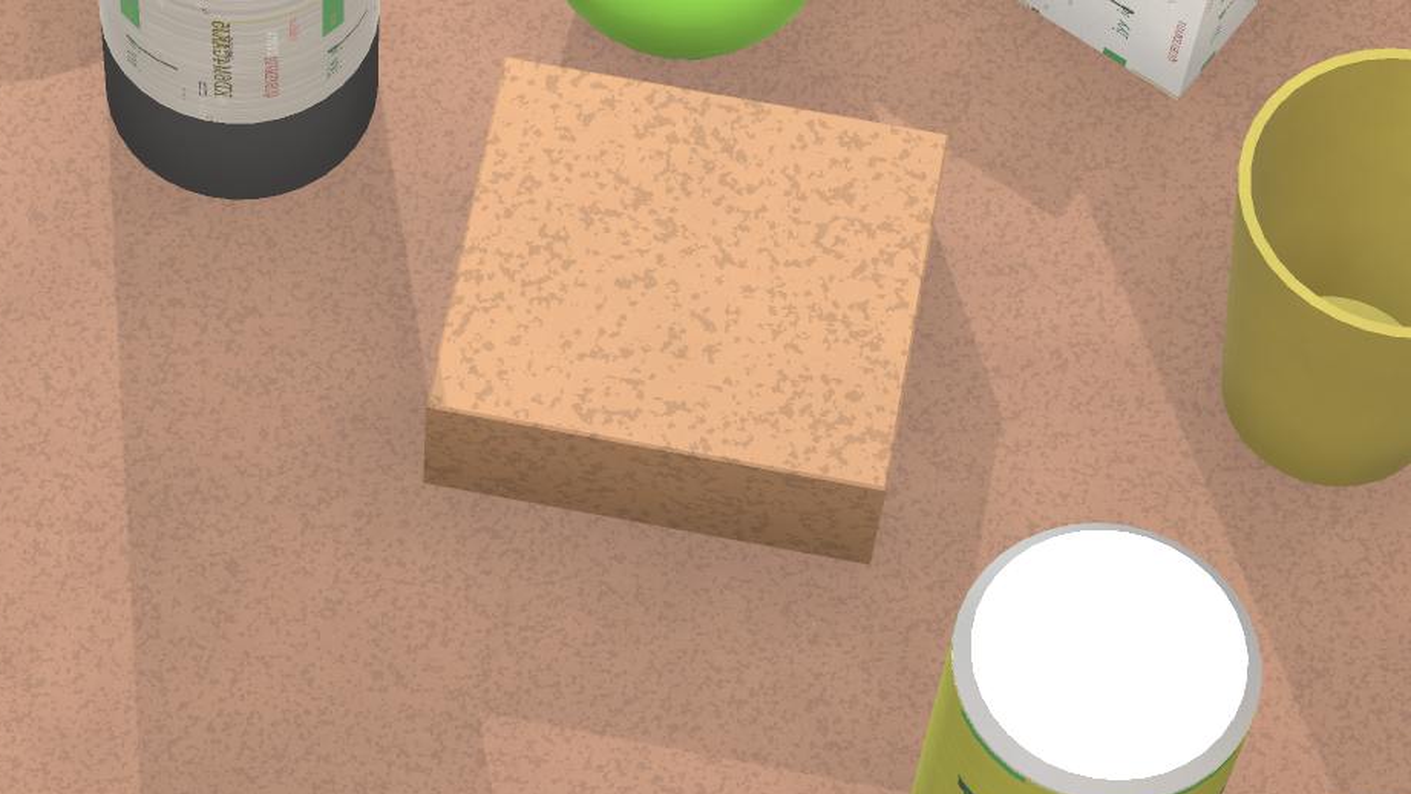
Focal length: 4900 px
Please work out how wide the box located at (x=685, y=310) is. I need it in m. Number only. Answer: 0.12
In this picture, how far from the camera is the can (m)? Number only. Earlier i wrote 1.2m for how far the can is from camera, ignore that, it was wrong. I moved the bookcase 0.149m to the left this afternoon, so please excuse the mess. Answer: 1.163
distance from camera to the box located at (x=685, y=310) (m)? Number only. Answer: 1.284
